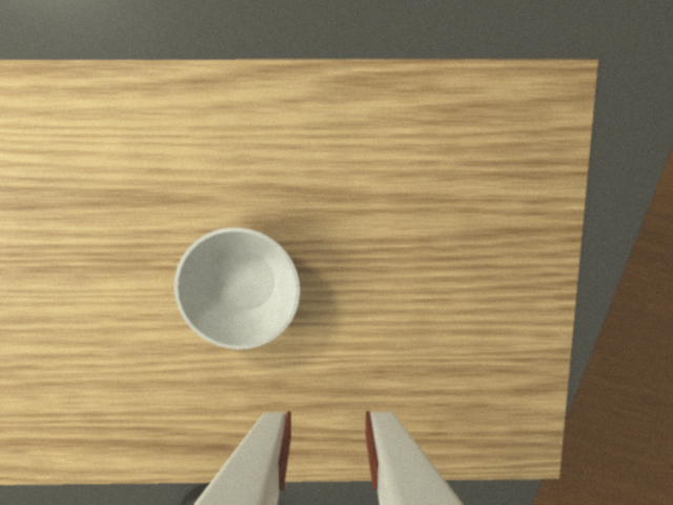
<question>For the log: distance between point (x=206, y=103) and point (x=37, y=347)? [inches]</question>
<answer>10.4 inches.</answer>
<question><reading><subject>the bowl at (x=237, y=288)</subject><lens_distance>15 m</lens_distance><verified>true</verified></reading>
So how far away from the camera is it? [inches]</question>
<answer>15 m can't be right. It looks like about 14.9 inches.</answer>
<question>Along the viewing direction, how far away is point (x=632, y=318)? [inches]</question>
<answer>47.6 inches.</answer>
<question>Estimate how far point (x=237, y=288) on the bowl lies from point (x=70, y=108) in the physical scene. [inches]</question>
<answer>7.8 inches.</answer>
